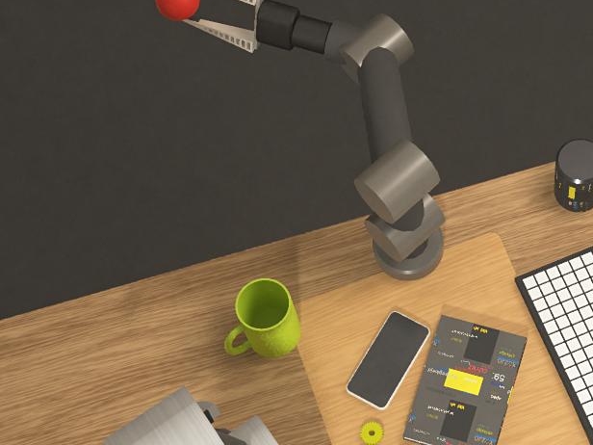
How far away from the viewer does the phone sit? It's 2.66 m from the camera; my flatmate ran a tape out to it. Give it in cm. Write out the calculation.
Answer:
Distance from the camera = 266.0 cm, as given
No estimate is needed, so the answer is 266.0 cm.
